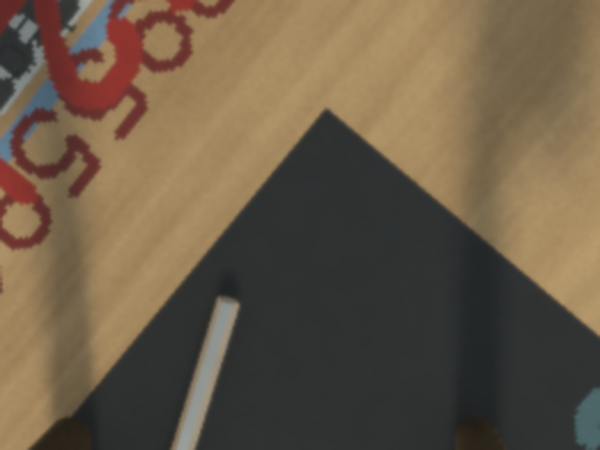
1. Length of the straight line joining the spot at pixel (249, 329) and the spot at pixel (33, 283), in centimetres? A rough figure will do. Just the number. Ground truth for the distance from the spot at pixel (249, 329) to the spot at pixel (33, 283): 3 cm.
3
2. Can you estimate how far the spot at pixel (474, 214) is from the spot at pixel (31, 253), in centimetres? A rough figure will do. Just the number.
6
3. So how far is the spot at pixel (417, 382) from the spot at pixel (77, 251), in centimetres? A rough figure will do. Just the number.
5
